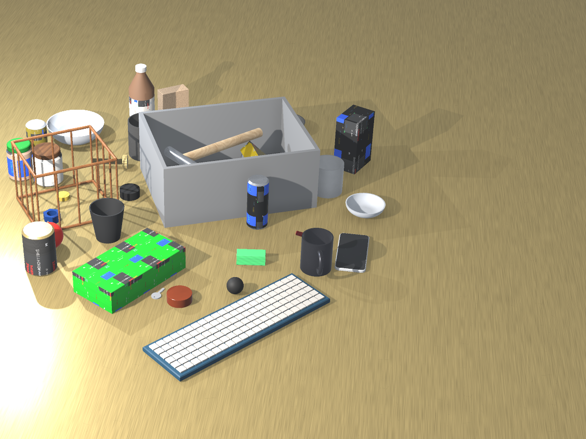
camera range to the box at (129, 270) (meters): 2.71
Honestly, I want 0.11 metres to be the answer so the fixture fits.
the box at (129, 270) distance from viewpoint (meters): 2.71
